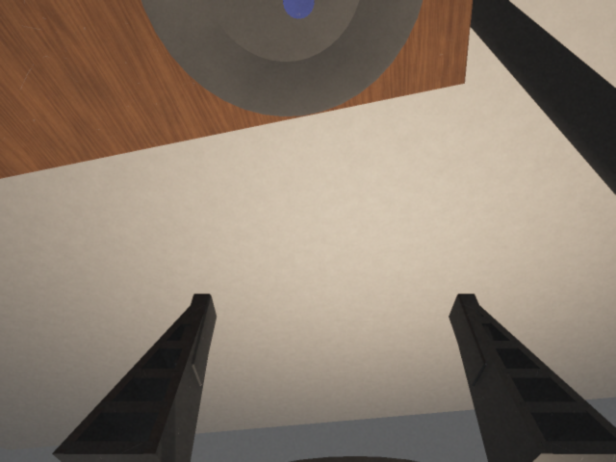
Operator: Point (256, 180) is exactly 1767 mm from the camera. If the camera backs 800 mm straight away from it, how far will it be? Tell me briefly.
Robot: That comes to 2567 mm.
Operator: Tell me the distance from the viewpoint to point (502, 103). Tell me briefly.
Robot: That's 1504 mm.
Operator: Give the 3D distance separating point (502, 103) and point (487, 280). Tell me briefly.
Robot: Straight line: 1265 mm.
